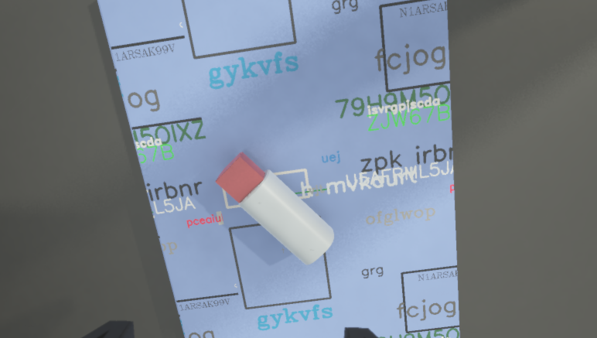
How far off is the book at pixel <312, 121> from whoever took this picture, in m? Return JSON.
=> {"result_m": 0.176}
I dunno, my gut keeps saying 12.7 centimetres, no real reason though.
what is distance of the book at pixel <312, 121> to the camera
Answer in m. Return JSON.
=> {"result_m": 0.176}
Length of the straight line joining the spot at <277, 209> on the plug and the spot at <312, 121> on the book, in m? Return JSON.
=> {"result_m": 0.041}
